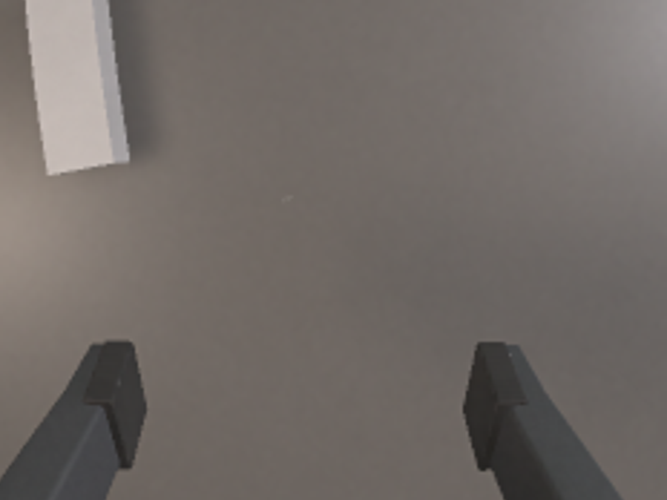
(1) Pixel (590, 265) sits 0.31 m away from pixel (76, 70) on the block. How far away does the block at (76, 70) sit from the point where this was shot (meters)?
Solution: 0.294 m
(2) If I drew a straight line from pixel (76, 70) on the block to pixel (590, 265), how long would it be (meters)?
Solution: 0.31 m
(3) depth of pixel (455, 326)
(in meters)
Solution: 0.363 m
